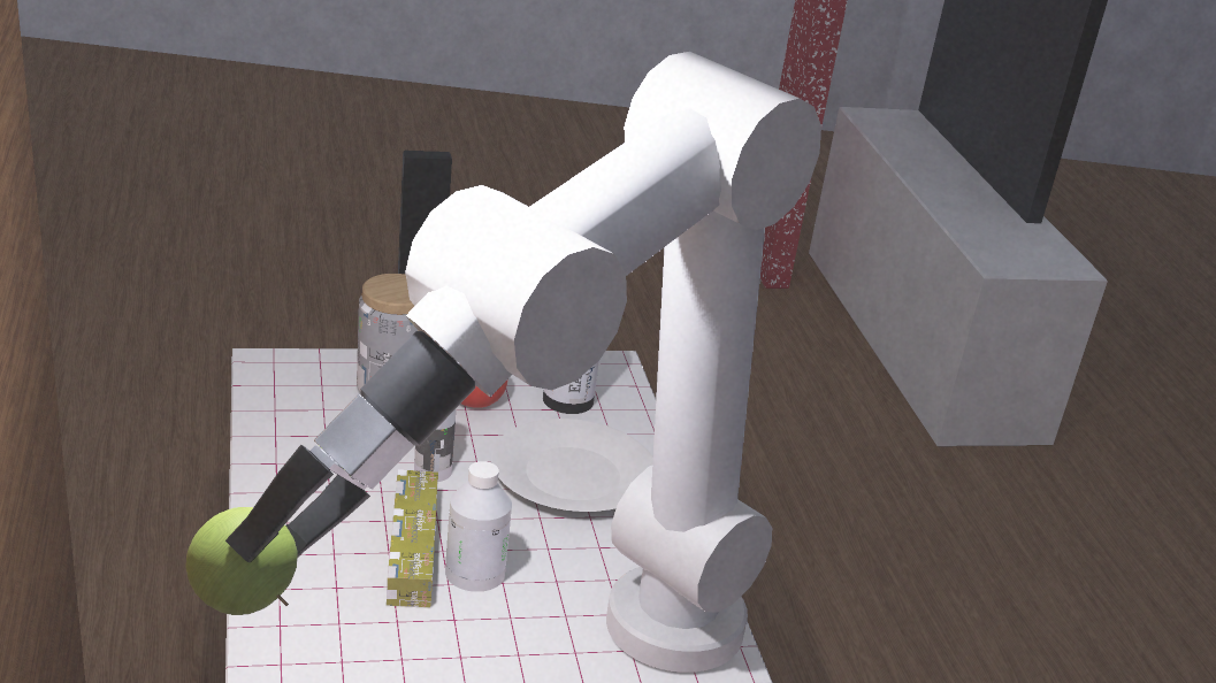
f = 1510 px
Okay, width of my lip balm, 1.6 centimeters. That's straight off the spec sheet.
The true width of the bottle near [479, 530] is 6 centimeters.
